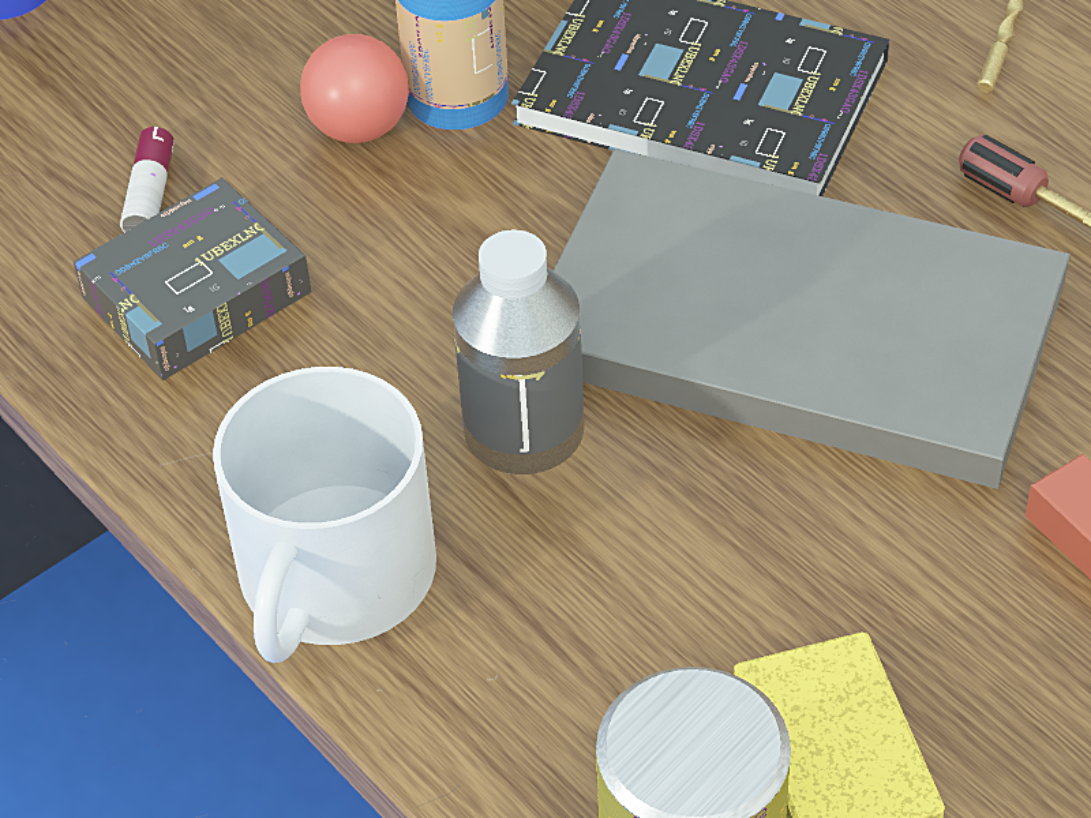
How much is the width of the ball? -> Around 5.5 cm.
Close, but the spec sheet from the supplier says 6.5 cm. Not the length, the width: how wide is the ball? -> 6.5 cm.
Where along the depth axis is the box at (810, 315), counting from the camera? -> Around 141.5 cm.
